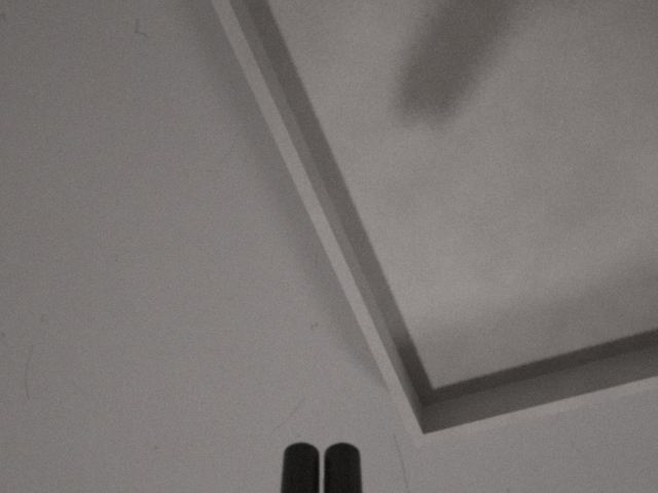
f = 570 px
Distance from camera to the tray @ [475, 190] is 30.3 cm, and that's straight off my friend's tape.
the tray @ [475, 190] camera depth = 30.3 cm
